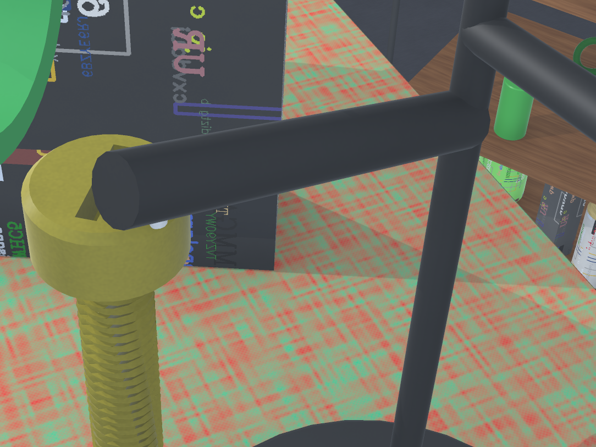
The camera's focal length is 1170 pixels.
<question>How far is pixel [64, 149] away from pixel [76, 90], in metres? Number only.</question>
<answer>0.252</answer>
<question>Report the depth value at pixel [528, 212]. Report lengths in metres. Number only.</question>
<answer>1.783</answer>
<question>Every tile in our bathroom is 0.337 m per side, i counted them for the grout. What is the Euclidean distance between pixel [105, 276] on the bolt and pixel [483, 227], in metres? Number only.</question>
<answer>0.37</answer>
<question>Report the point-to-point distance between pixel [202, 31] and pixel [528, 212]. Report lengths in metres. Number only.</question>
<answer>1.397</answer>
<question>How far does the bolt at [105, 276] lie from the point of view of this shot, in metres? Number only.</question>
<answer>0.207</answer>
